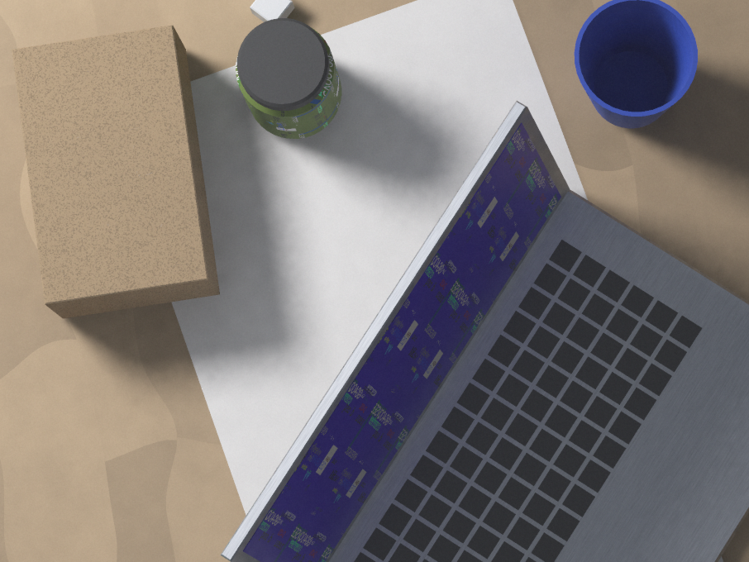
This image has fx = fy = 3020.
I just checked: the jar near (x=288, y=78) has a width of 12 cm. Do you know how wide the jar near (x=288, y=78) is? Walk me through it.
True size ≈ 12.0 cm, as given
No estimate is needed, so the answer is 12.0 cm.
